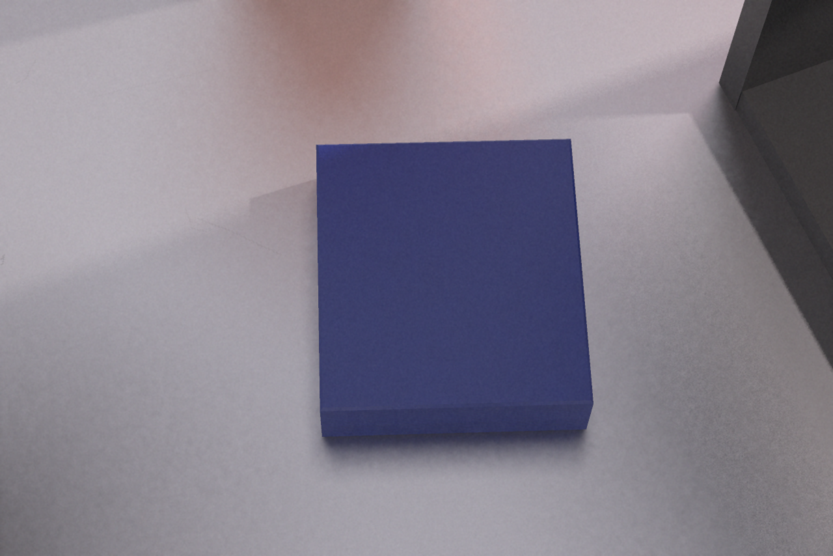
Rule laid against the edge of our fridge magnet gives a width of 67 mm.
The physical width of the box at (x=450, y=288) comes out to 78 mm.
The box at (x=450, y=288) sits 536 mm from the camera.
